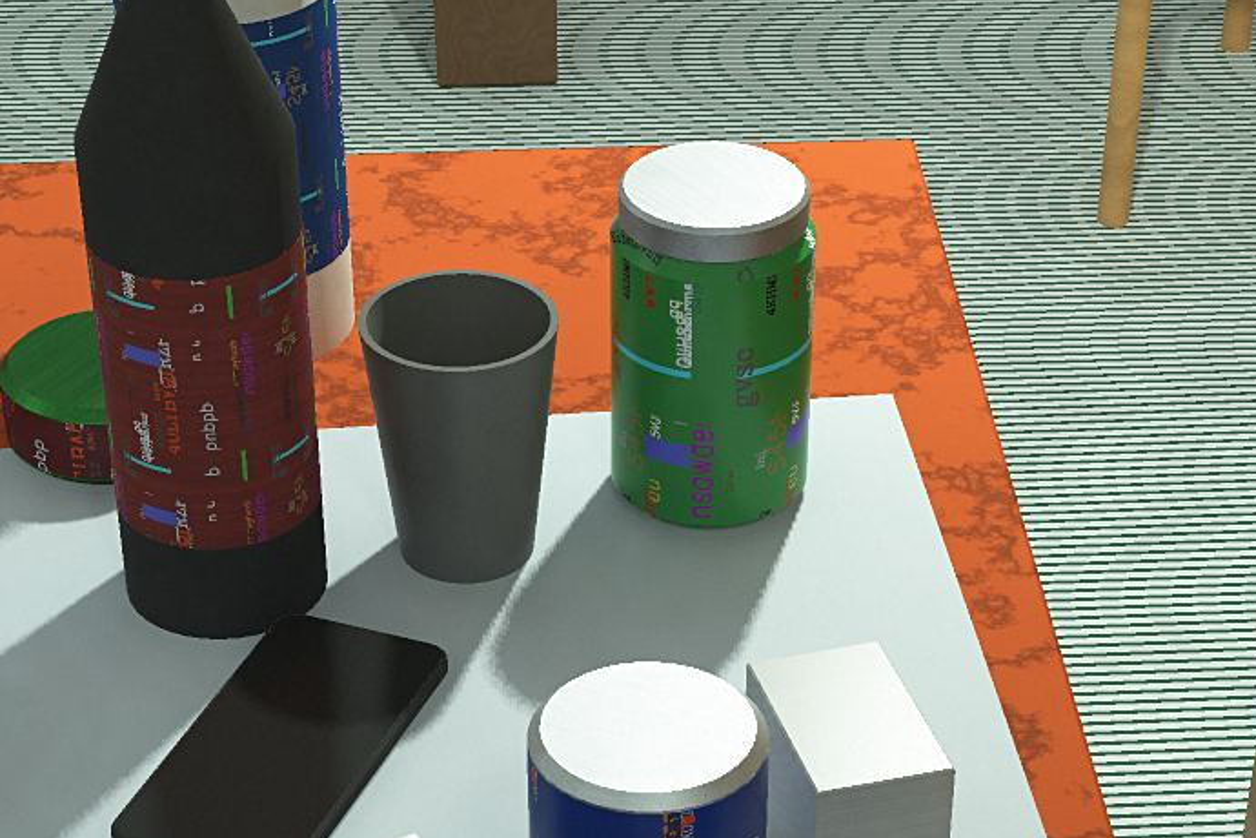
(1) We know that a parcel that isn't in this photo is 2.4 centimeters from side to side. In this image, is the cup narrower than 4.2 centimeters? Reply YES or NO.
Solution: NO
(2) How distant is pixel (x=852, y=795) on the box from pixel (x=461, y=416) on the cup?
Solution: Around 24.1 centimeters
